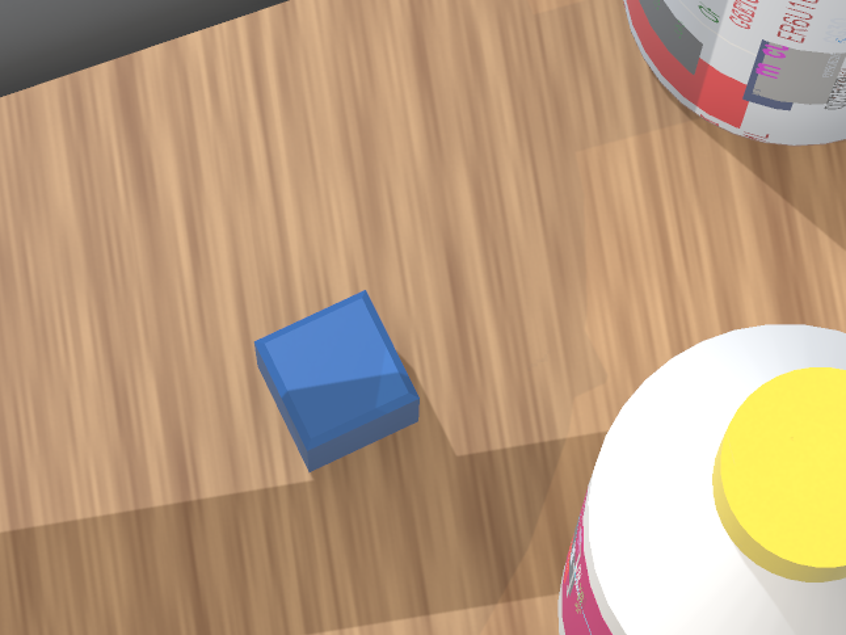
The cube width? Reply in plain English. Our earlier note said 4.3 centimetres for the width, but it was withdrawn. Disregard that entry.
In reality, the cube is 2.4 centimetres wide.
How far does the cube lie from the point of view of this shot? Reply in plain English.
In camera coordinates, the cube has a depth of 63.3 centimetres.
